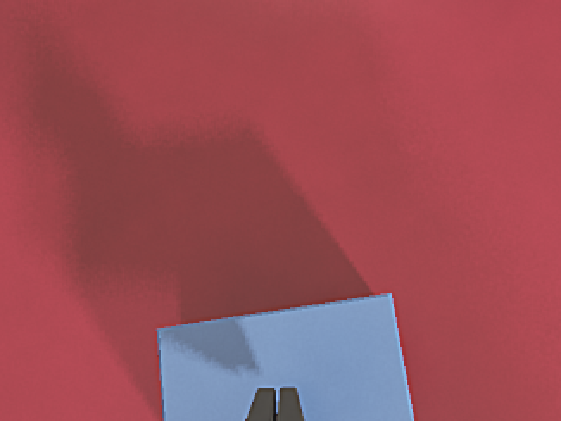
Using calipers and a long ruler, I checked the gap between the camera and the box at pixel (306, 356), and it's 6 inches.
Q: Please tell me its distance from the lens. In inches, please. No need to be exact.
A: 6
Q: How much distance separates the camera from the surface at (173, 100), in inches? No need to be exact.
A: 8
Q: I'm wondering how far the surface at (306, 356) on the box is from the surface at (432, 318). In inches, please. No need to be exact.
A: 2
